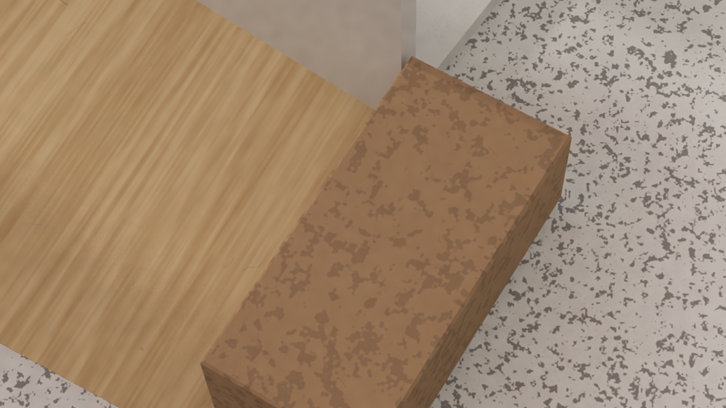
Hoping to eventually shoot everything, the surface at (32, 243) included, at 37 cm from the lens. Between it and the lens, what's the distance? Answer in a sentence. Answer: The range from the camera to the surface at (32, 243) is 45.9 cm.
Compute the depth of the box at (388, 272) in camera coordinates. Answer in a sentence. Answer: Measured from the camera, the box at (388, 272) is 41.2 cm away.
